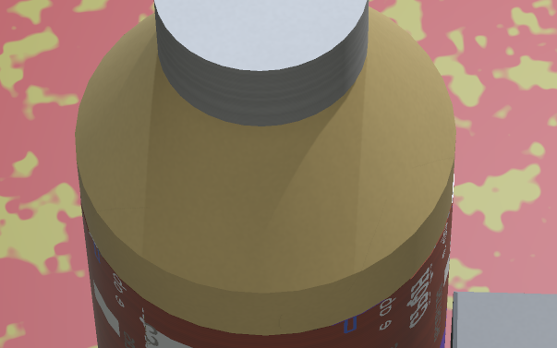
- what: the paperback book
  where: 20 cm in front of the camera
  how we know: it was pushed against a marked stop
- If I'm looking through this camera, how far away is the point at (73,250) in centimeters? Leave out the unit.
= 55.2
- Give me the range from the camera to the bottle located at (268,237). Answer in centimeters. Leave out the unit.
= 44.8
